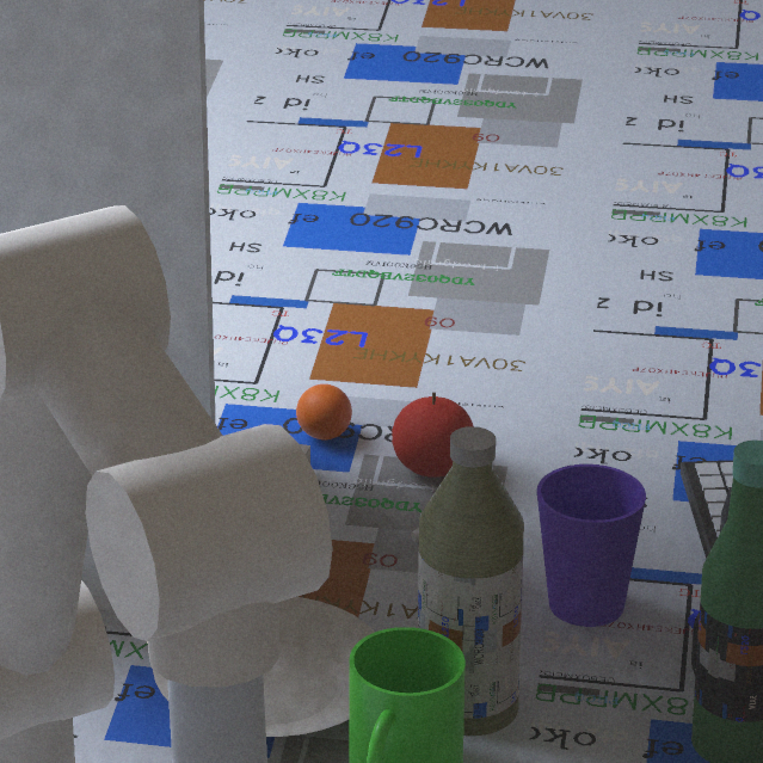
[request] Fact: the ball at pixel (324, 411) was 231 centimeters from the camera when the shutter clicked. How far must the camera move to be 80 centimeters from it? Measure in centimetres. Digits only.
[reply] 151
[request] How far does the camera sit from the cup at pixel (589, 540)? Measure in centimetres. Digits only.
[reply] 205
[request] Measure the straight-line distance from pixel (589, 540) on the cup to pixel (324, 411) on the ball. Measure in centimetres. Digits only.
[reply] 32
